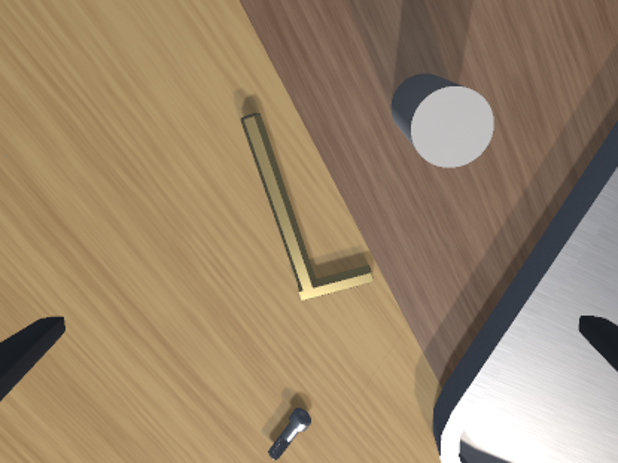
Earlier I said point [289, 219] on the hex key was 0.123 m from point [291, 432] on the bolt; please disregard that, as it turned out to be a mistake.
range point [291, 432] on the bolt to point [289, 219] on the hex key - 0.1 m.
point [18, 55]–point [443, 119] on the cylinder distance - 0.151 m.
